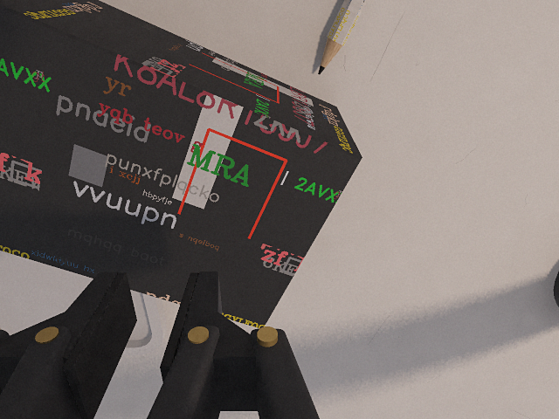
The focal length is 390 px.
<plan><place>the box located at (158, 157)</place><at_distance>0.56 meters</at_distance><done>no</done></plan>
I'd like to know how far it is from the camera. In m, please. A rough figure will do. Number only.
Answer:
0.14
